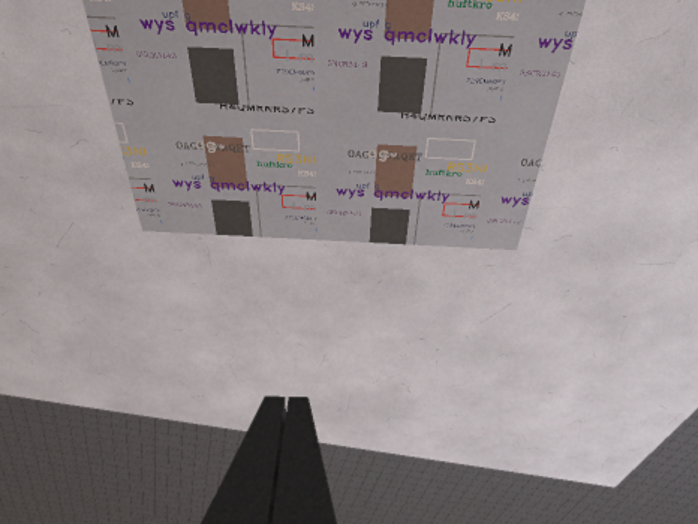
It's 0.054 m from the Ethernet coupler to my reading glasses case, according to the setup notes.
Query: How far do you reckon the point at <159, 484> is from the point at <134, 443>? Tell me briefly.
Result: Around 0.229 m.
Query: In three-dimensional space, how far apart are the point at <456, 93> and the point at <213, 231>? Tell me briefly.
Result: About 0.153 m apart.
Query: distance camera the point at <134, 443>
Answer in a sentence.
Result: I'd estimate 1.771 m.
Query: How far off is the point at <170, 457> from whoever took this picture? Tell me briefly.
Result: 1.813 m or so.
